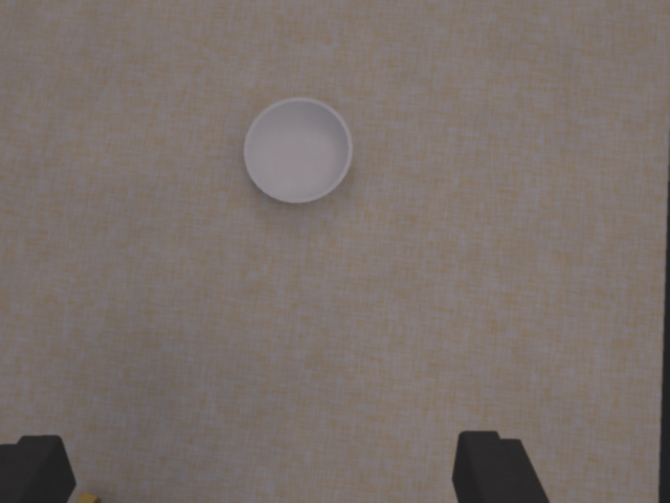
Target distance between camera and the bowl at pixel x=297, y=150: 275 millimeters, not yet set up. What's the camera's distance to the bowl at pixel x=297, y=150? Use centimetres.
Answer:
35.5 centimetres
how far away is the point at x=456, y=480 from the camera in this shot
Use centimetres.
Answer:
11.5 centimetres
